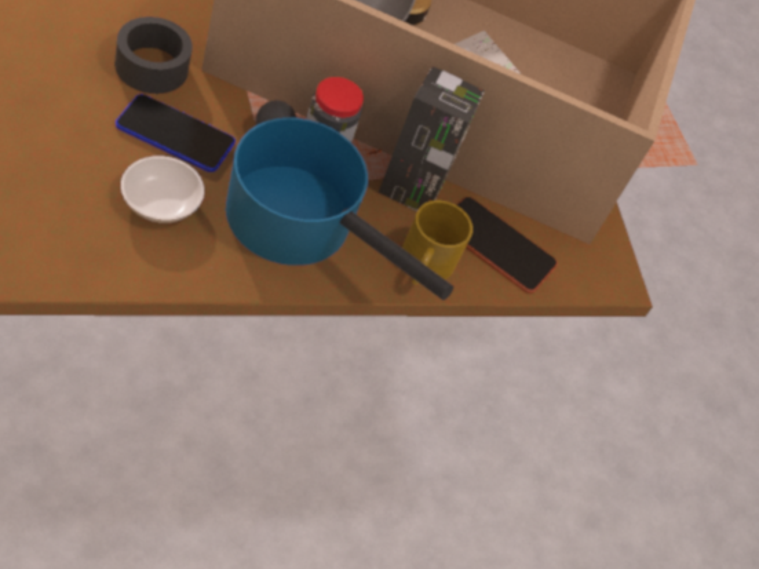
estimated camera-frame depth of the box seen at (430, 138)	1.52 metres
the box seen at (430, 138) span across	0.07 metres
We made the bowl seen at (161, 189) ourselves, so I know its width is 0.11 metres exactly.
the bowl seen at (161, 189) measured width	0.11 metres
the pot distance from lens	1.7 metres
